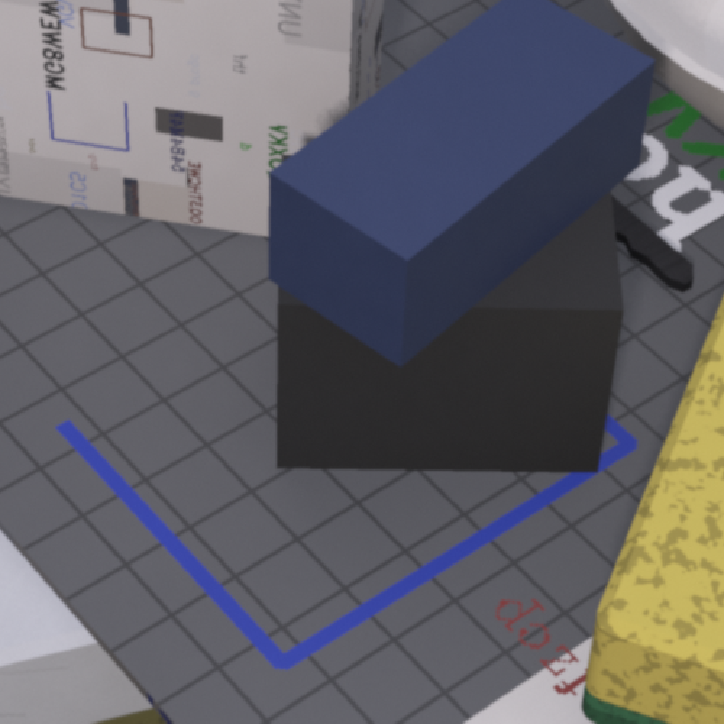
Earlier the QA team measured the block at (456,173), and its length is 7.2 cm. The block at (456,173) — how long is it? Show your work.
Physical span ≈ 7.2 cm (from the question)
There's nothing to calculate: the length is 7.2 cm.
